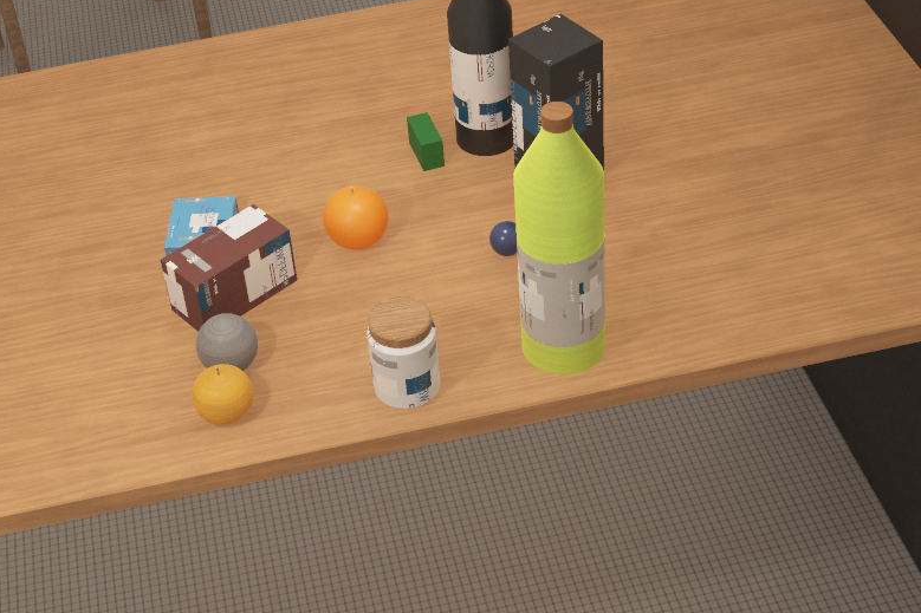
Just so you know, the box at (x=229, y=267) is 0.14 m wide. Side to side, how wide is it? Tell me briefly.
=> 0.14 m, as you mentioned.
